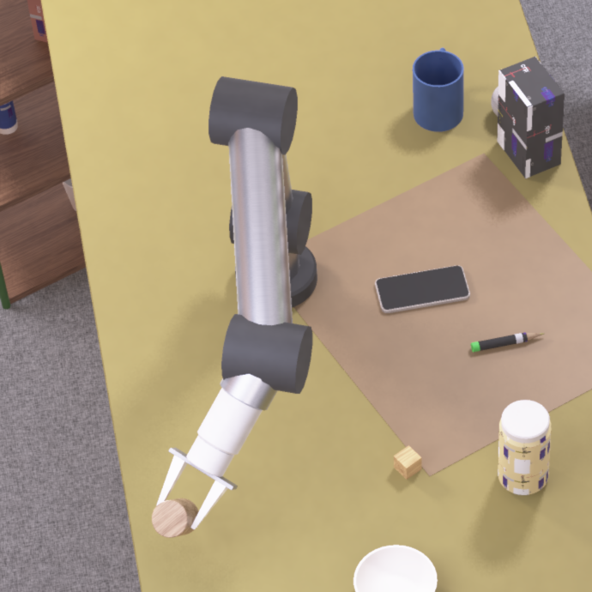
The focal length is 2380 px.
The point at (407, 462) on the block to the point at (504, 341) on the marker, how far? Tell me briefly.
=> ~28 cm
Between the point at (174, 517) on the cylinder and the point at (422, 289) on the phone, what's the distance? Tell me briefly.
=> About 64 cm, straight-line.
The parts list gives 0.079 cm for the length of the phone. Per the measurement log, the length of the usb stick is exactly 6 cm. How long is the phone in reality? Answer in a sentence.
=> That 0.079 cm doesn't fit this picture. I'd estimate 14 cm.
